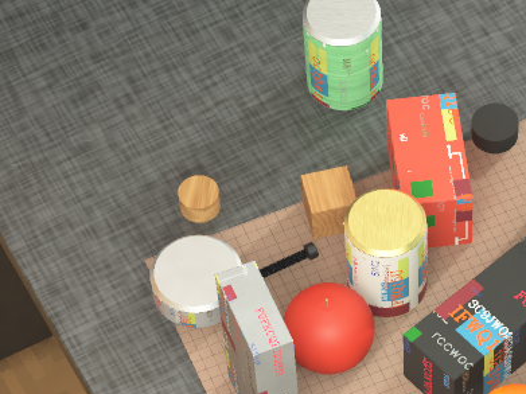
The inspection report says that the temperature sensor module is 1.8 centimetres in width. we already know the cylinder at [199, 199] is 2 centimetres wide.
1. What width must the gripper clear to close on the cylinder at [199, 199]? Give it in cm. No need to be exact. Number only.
2
